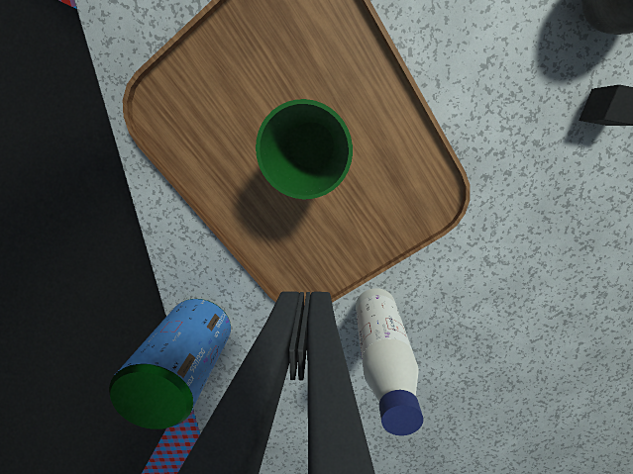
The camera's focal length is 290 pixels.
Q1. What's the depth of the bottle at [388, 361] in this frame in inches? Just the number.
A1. 9.4

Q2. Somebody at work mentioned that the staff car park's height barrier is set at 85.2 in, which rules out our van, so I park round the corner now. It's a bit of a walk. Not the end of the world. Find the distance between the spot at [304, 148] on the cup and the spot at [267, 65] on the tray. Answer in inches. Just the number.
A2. 3.1

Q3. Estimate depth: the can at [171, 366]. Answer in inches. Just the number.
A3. 10.4

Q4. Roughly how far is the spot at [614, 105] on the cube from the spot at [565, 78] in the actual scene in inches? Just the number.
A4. 1.8

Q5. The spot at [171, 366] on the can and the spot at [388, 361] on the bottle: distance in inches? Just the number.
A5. 7.3

